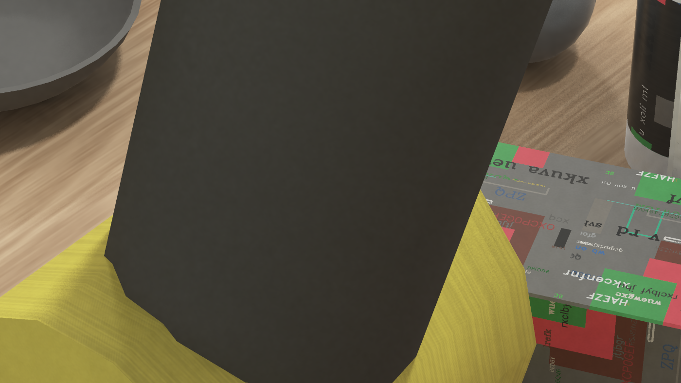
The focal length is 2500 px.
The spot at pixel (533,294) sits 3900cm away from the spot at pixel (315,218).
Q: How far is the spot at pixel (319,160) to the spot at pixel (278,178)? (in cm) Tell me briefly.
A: roughly 1.2cm
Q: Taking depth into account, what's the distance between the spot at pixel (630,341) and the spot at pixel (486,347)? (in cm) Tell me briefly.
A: 12.1cm
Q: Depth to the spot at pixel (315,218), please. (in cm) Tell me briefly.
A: The spot at pixel (315,218) sits about 55.1cm away.
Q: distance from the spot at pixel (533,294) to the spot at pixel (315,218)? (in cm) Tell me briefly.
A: It looks closer to 22.4cm, so I'd double-check that 3900cm.
